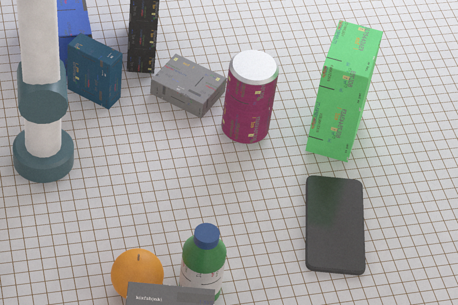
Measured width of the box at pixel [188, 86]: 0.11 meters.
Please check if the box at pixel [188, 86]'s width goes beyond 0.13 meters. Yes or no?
No
